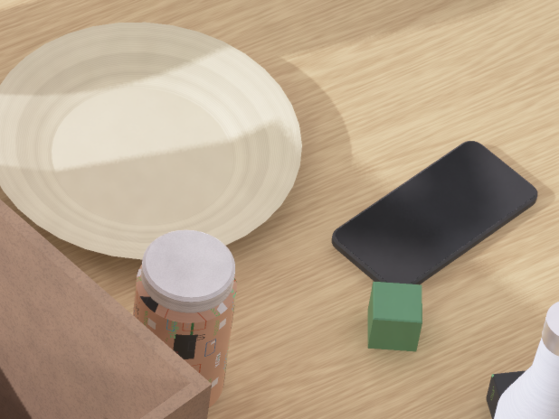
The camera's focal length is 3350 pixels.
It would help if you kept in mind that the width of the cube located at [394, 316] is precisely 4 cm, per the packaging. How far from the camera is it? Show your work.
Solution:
True size = 4.0 cm (as stated)
Edge pixels: (367, 314), (422, 318)
Size in the image = √((422 - 367)² + (318 - 314)²) = 55 px
Distance = focal length × true size / size in the image = 3350 × 4.0 / 55 = 243.6 cm
